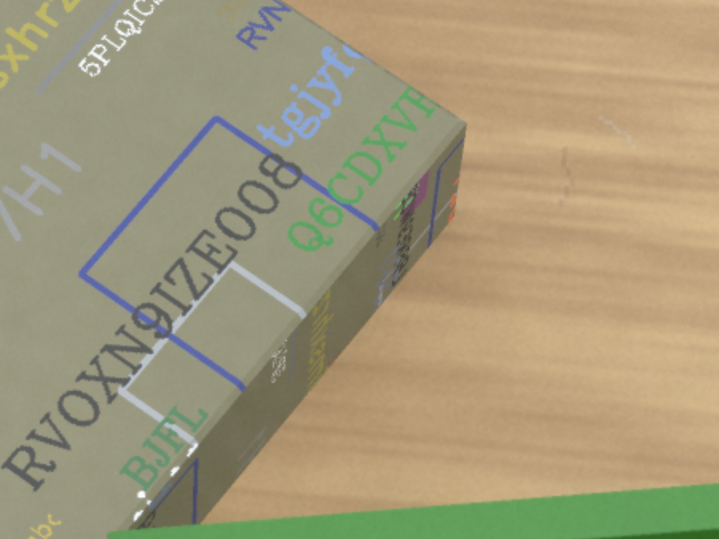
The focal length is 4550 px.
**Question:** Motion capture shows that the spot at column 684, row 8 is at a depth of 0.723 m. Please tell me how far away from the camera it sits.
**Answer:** The stated value is 0.723 m.

